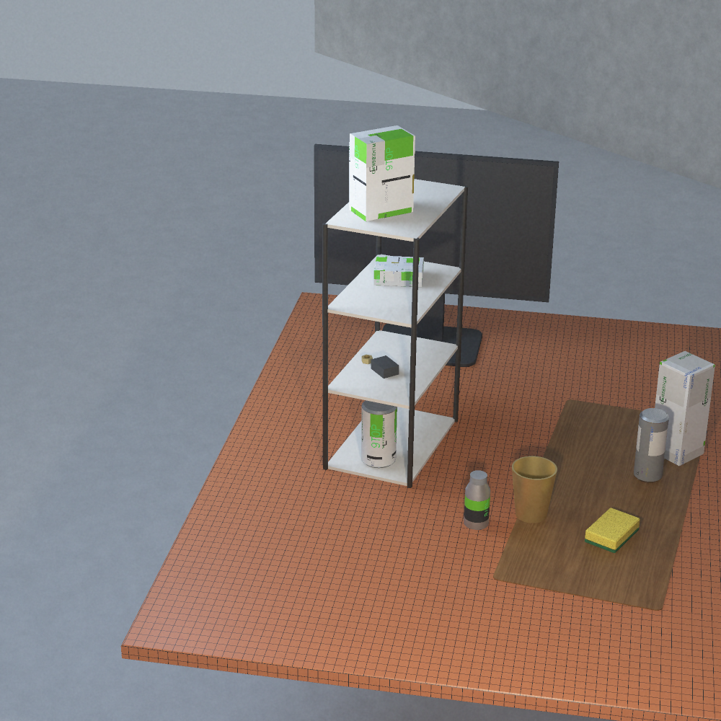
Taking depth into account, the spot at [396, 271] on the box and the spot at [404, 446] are 1.2 feet apart.
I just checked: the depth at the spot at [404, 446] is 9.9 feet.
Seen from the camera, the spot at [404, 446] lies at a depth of 9.9 feet.
